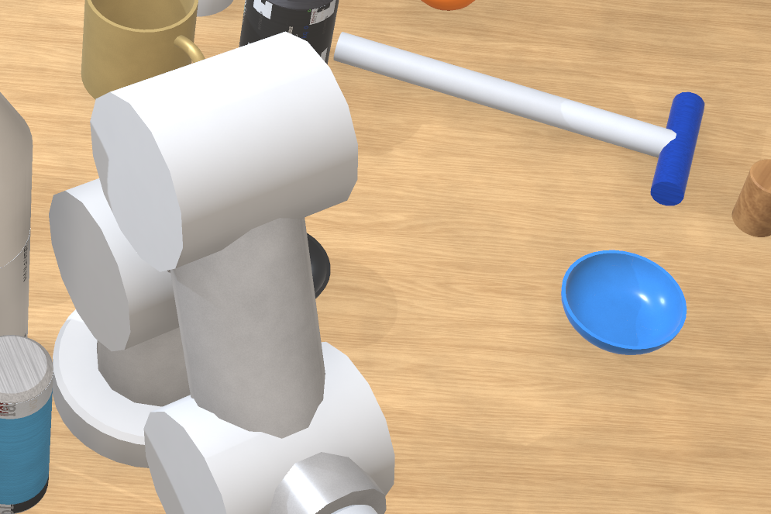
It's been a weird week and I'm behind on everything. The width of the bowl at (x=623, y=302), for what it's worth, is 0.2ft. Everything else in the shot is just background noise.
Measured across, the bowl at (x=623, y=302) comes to 0.2ft.
